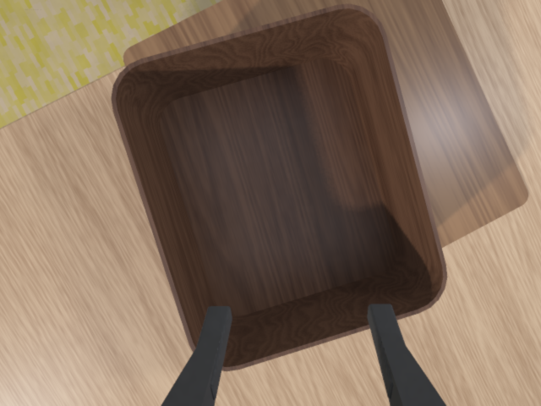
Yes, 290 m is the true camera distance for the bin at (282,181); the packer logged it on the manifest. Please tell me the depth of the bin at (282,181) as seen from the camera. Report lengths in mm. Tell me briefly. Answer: Roughly 291 millimetres. The 290 m figure must have the wrong number or unit.
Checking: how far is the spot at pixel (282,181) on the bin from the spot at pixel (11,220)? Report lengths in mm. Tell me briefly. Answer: Estimated: 236 millimetres.
